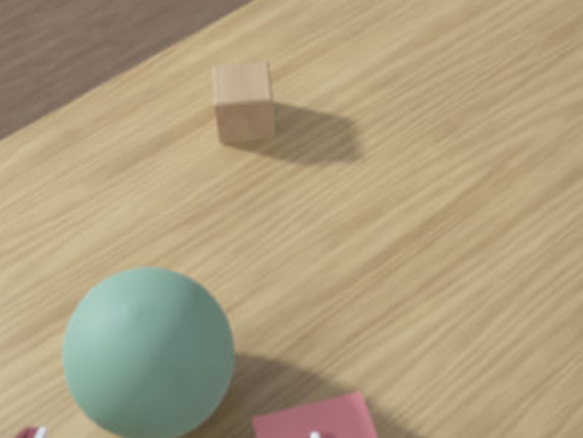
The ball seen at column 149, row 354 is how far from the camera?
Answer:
Maybe 8.7 in.
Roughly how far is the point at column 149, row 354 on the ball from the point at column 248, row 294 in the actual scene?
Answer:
~3.1 in
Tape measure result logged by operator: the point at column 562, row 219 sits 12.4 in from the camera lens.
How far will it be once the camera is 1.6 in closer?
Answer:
That comes to 10.8 in.
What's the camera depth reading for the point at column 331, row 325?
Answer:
11.3 in.
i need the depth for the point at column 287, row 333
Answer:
It's 11.2 in away.
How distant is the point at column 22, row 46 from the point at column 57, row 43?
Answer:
1.5 in
